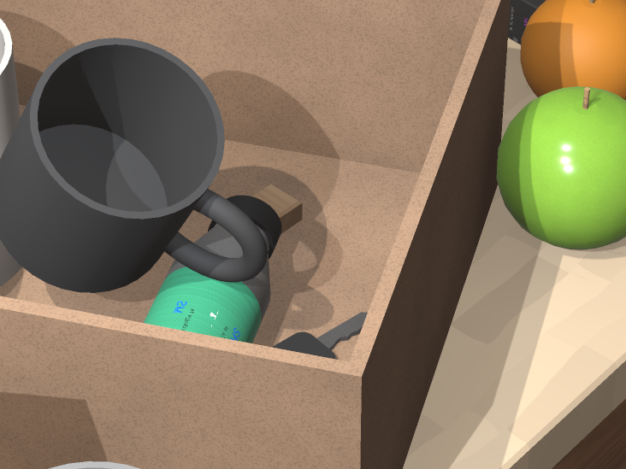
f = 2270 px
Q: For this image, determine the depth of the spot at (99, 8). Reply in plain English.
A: 41.2 inches from the camera.
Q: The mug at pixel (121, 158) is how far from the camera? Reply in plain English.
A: Looks like 37.8 inches.
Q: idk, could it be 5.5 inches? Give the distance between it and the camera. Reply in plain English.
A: About 37.8 inches from the camera.
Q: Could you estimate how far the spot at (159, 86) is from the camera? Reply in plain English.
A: Roughly 36.2 inches.
